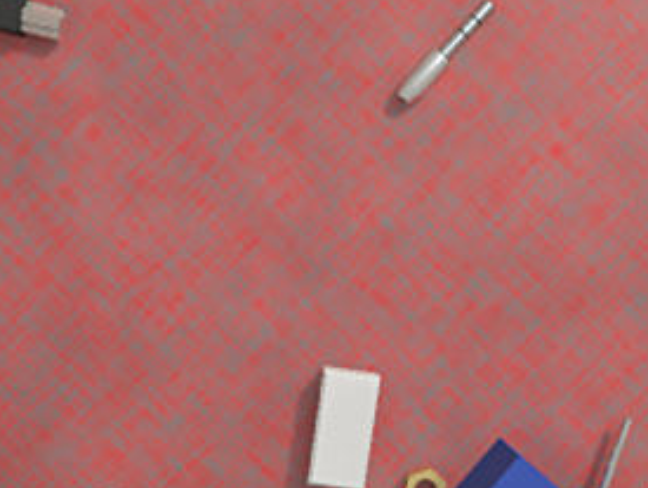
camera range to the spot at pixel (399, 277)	43.6 cm.
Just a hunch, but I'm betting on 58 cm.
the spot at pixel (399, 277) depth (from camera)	43.6 cm.
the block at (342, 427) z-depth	41.9 cm.
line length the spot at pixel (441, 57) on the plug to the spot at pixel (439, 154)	3.9 cm.
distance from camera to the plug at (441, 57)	42.6 cm.
